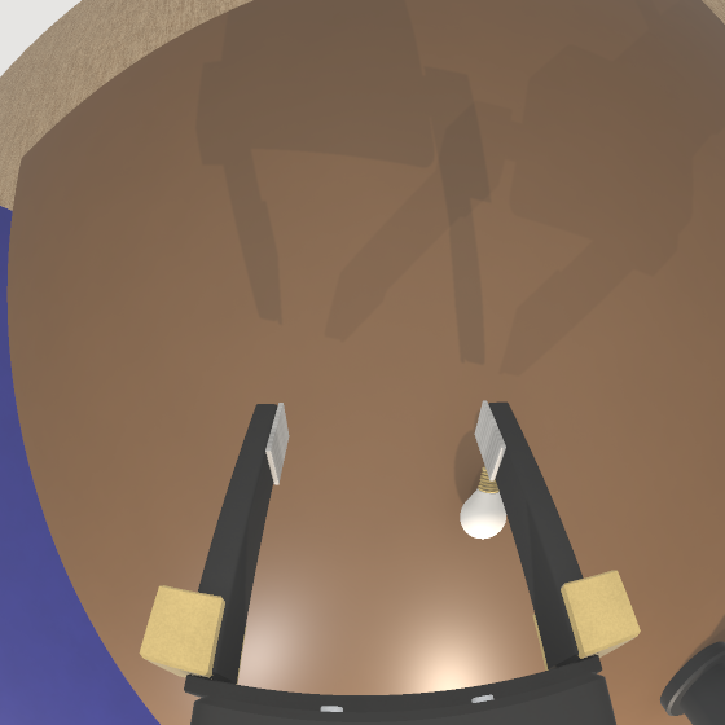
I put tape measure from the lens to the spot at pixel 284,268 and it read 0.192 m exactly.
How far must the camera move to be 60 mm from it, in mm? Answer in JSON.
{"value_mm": 132}
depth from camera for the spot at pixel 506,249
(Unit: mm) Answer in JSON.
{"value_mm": 177}
